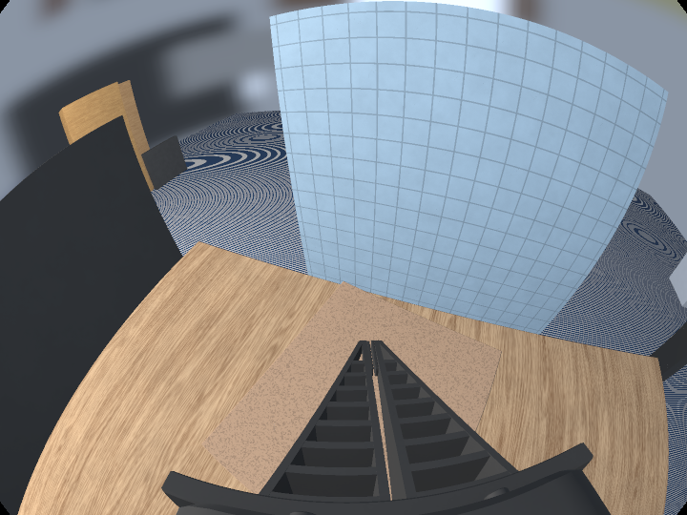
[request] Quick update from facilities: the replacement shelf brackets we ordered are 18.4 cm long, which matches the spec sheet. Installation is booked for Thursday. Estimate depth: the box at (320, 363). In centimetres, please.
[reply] 22.4
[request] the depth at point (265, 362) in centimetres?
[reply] 27.3
